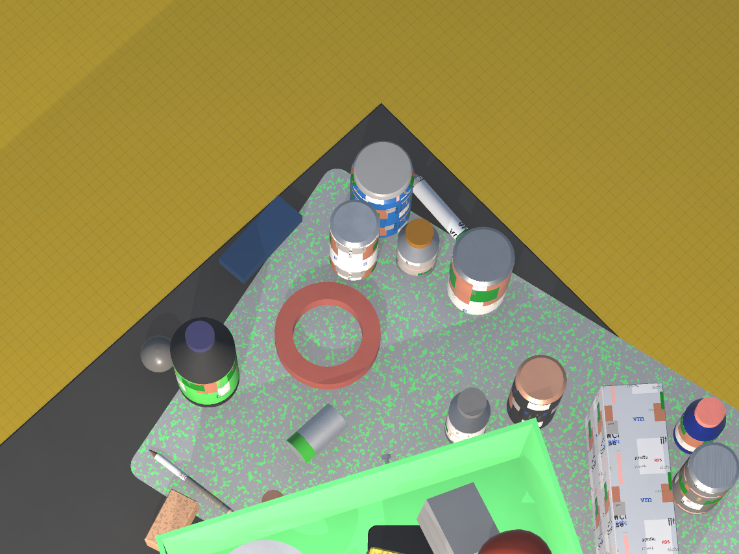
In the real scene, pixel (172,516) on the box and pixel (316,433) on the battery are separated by 0.6 ft, point to point.
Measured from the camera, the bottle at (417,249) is 8.1 ft away.
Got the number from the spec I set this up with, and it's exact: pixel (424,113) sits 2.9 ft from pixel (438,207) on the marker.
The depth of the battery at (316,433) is 7.9 ft.
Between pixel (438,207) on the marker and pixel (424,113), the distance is 2.9 ft.
